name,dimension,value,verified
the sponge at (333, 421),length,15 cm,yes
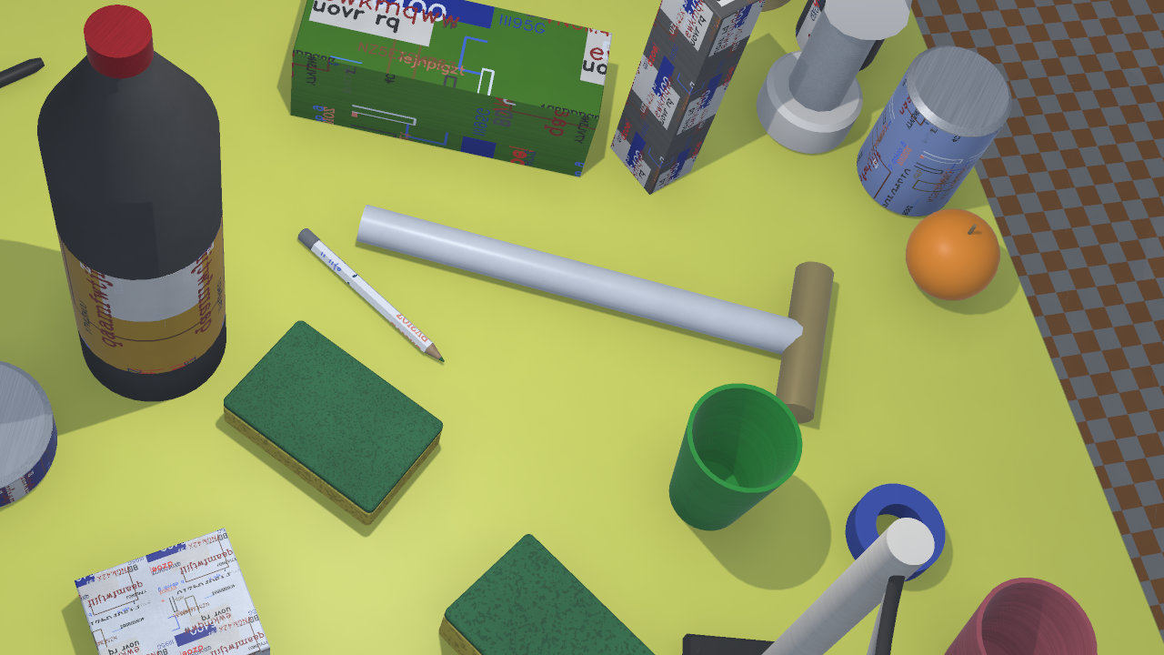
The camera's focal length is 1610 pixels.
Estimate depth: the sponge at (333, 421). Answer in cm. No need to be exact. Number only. 124
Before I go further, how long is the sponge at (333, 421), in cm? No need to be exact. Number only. 15
